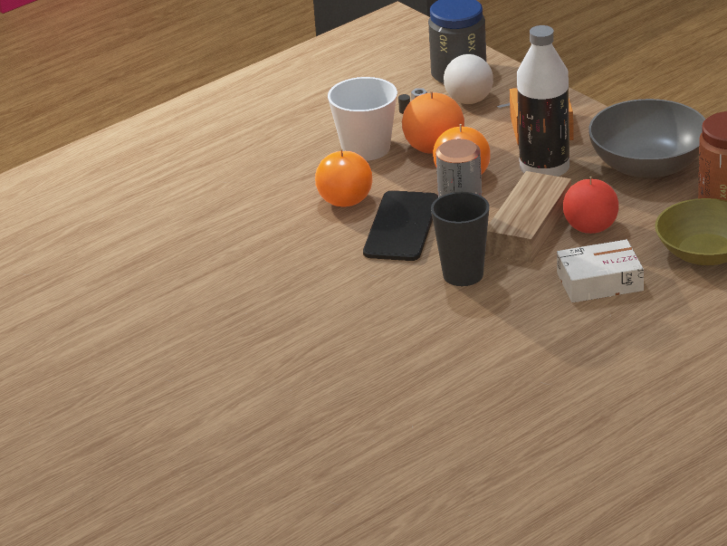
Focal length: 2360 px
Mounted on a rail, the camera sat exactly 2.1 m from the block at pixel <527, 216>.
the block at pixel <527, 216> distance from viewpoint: 2.1 m.
